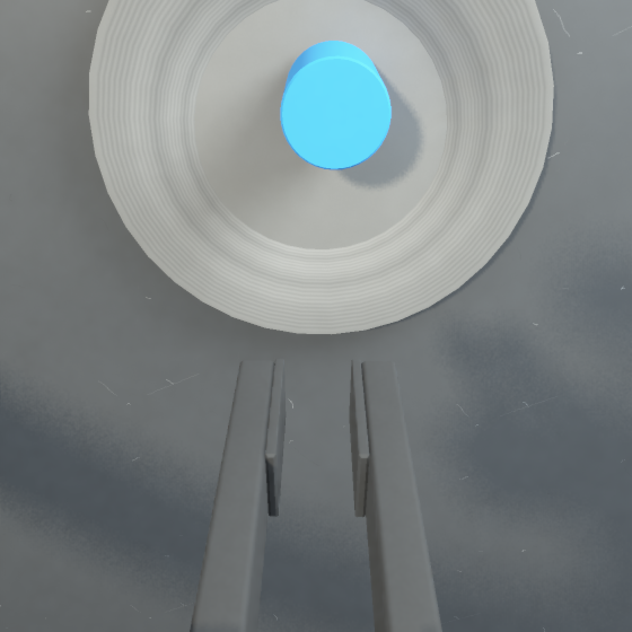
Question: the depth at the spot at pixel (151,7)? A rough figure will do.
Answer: 26 centimetres.

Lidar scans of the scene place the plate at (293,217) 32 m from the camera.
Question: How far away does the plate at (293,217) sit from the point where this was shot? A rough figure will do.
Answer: It looks closer to 32 centimetres, so I'd double-check that 32 m.

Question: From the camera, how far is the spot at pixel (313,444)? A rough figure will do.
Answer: 40 centimetres.

